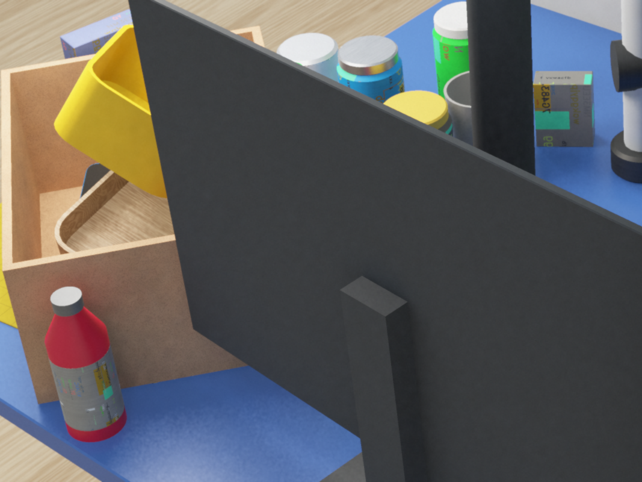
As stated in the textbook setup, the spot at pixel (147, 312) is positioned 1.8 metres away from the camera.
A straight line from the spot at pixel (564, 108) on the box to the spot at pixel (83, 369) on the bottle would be 0.7 metres long.
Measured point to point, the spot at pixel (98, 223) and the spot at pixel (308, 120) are 0.5 metres apart.
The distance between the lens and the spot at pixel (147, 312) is 1.8 metres.
